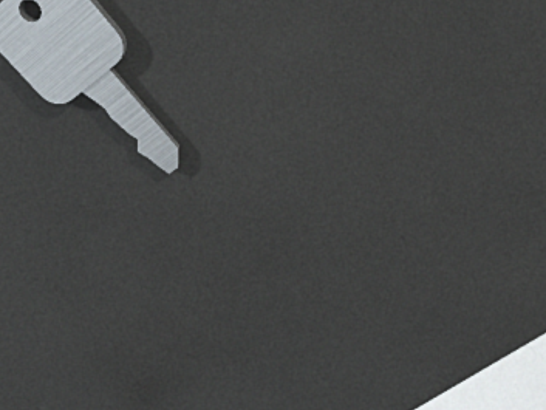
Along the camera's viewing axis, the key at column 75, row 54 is 5 inches out.
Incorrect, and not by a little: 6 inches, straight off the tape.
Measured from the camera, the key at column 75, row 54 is 6 inches away.
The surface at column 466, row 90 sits 6 inches from the camera.
